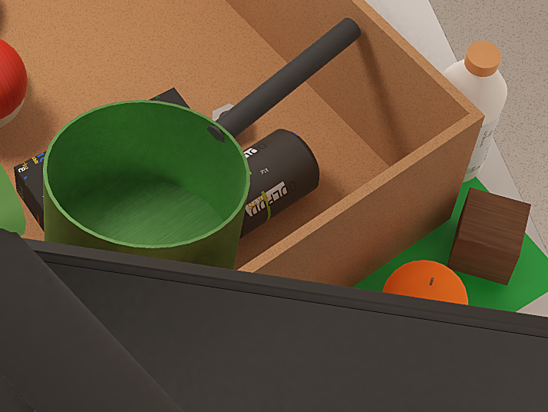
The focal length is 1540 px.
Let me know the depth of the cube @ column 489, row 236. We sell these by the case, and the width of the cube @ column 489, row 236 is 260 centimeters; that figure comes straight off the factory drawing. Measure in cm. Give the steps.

260 centimeters can't be right, so I'll go by the picture.
Physical size ≈ 5.8 cm
Endpoints: (457, 227), (521, 245)
Apparent size = sqrt((521 - 457)^2 + (245 - 227)^2) = 66 px
Depth = focal length * physical size / apparent size = 1540 * 5.8 / 66 = 135.3 cm
